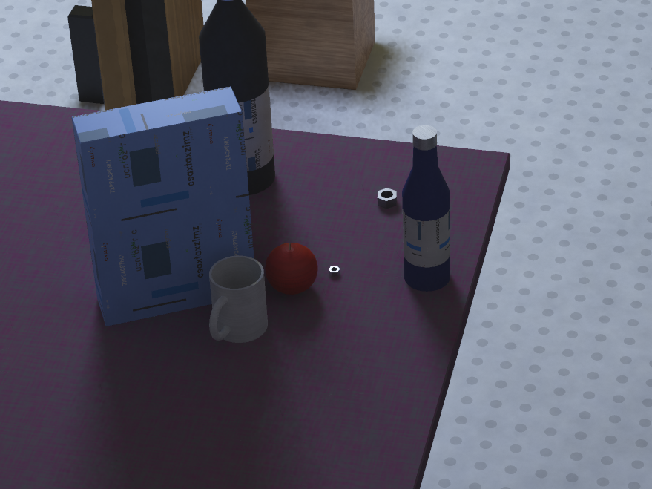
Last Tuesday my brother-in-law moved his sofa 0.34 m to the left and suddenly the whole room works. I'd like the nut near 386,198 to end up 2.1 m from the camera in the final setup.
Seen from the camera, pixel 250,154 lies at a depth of 2.89 m.
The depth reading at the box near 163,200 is 2.63 m.
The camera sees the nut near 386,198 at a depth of 2.89 m.
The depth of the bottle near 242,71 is 2.81 m.
